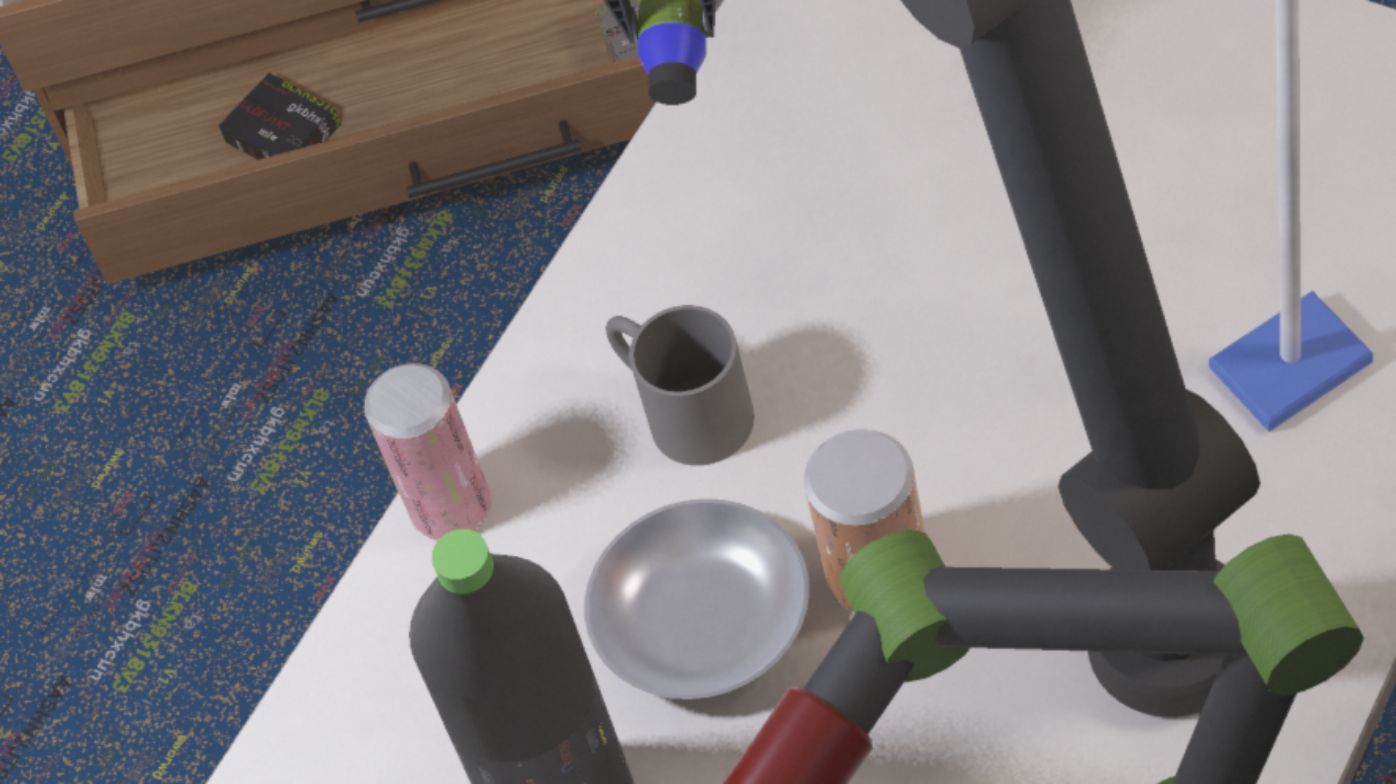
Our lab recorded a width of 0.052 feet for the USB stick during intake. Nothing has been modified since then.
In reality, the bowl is 0.5 feet wide.
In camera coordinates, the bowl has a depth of 6.8 feet.
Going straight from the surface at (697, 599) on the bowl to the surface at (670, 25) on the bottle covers 1.2 feet.
